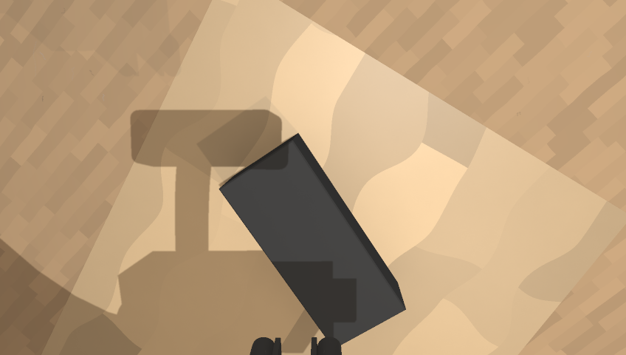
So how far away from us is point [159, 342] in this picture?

0.303 m.

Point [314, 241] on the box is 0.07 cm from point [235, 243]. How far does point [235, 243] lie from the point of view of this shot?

0.282 m.

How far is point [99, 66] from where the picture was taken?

0.261 m.

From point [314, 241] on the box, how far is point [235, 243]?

I think there's been a mix-up: it looks like 0.07 m, not 0.07 cm.

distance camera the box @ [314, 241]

0.24 m.

